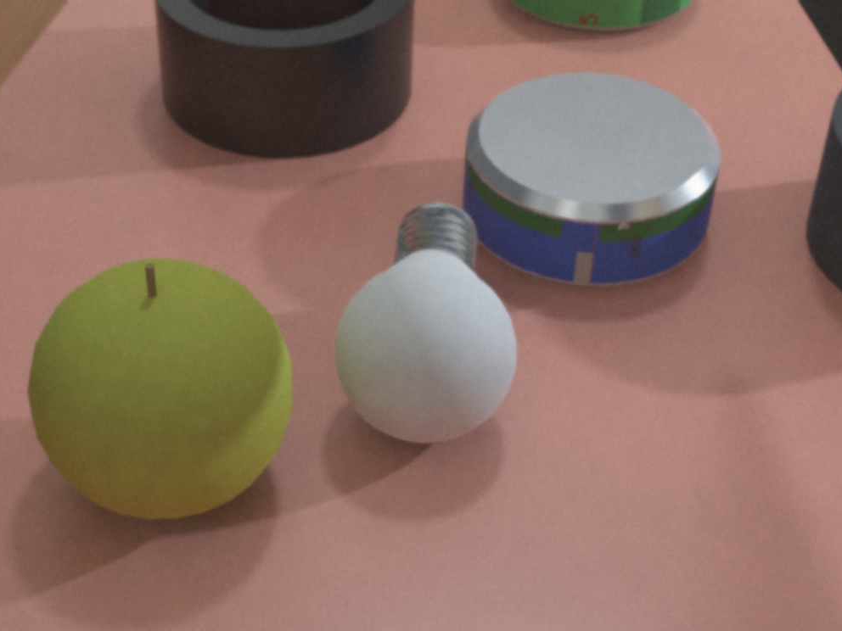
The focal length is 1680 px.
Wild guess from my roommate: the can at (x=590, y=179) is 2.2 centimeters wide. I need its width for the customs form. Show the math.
Depth ≈ 55.8 cm
Endpoints: (464, 168), (714, 191)
Apparent size = √((714 - 464)² + (191 - 168)²) = 251 px
Actual size = depth × apparent size / focal length = 55.8 × 251 / 1680 = 8.3 cm
